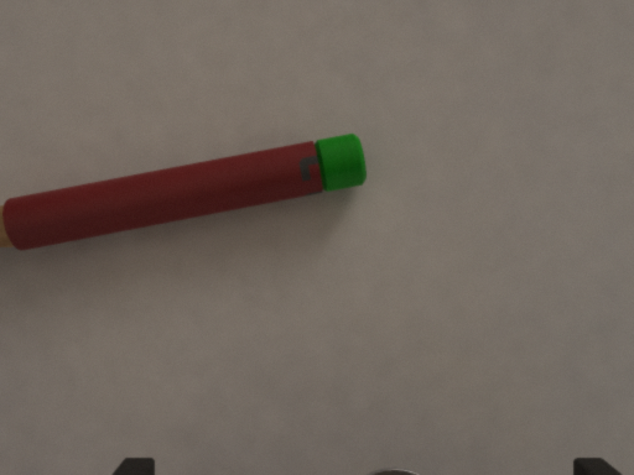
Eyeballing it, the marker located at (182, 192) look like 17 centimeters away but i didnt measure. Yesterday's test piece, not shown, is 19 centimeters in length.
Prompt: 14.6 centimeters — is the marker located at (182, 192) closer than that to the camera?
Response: yes

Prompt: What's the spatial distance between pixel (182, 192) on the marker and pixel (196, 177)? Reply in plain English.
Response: Looks like 0.4 centimeters.

